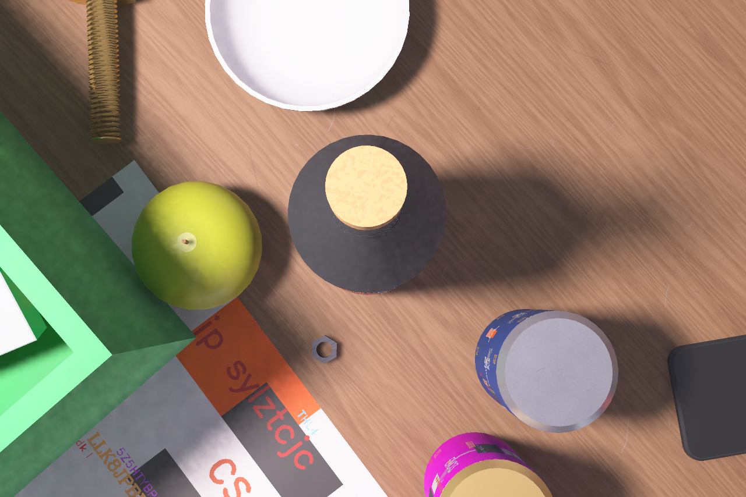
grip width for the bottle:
74 mm
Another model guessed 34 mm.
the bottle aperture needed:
74 mm
